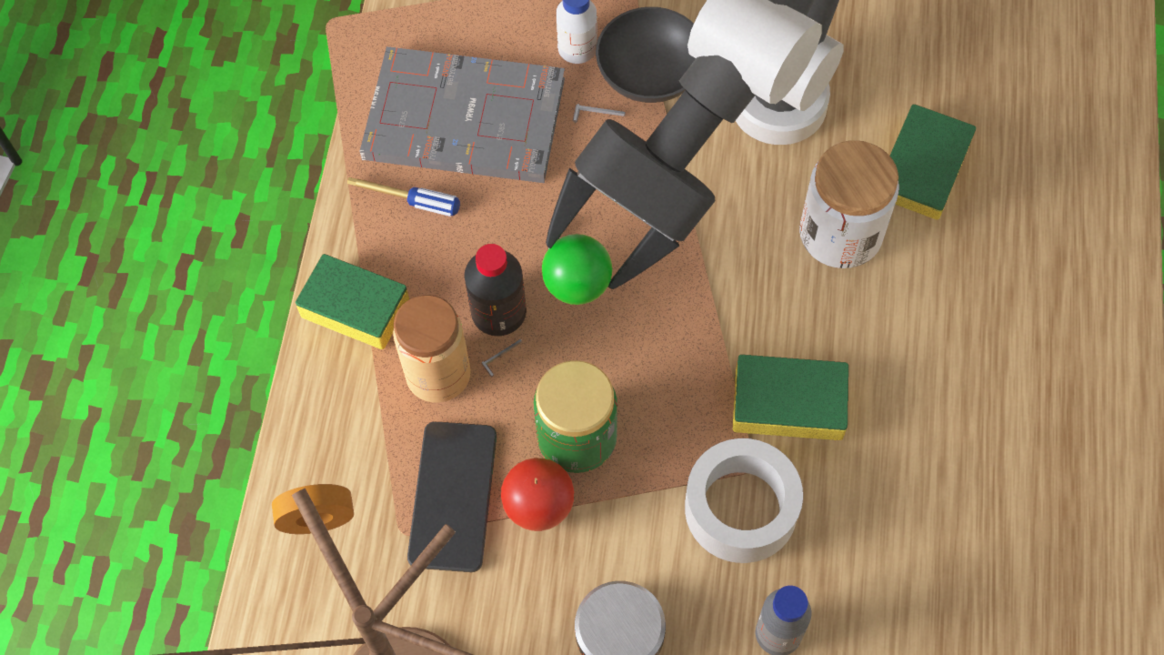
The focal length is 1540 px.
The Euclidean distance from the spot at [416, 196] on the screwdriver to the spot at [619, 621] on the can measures 51 centimetres.
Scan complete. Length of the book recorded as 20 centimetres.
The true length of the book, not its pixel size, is 20 centimetres.
